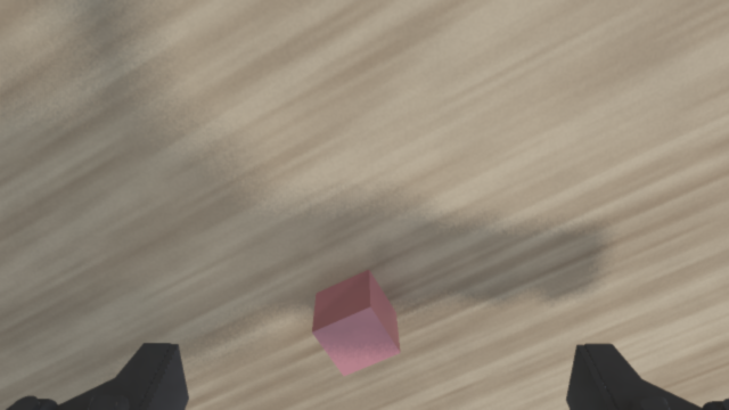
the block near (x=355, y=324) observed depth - 14.8 cm
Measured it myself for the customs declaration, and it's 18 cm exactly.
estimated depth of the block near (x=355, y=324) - 18 cm
